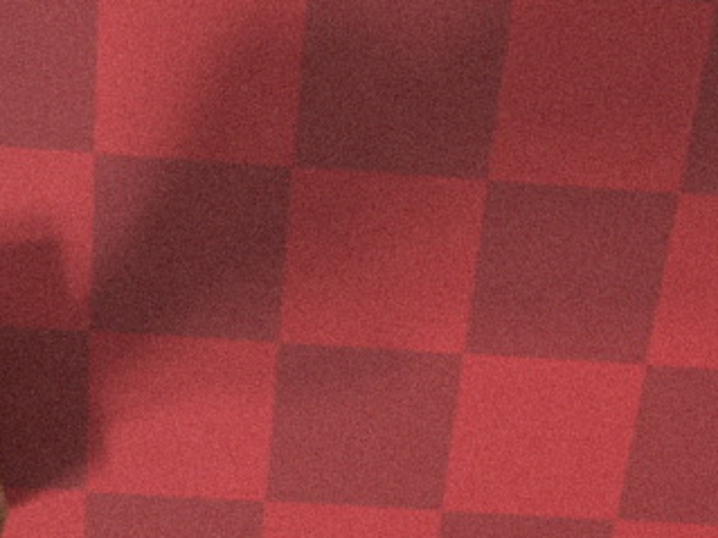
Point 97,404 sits 18.5 cm from the camera.
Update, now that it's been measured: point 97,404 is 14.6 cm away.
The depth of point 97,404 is 14.6 cm.
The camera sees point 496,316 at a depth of 14.4 cm.
